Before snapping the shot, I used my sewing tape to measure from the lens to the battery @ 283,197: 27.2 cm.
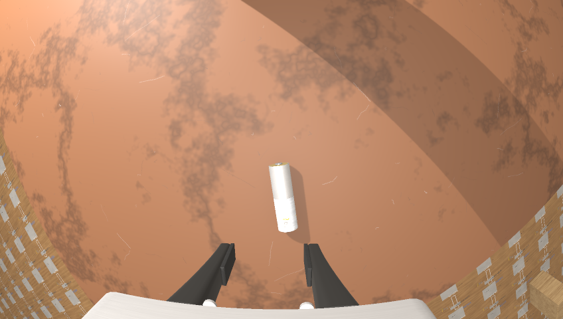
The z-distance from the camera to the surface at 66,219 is 30.8 cm.
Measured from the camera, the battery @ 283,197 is 27.2 cm away.
